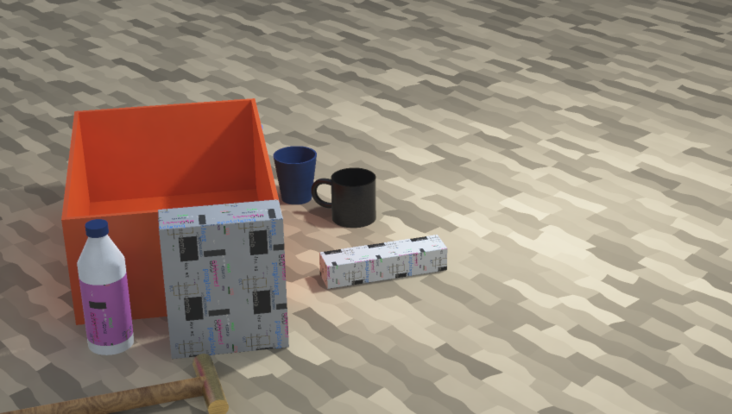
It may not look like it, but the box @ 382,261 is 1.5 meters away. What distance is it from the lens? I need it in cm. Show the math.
Depth = 150.0 cm (your figure)
So the depth is 150.0 cm.
